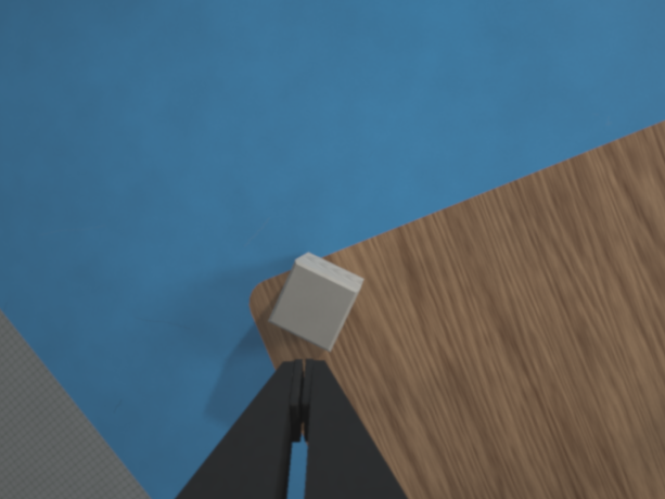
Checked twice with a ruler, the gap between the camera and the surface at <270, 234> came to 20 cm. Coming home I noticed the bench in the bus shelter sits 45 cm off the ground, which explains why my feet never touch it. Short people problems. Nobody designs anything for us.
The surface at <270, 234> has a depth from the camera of 20 cm.
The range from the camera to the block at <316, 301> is 17 cm.
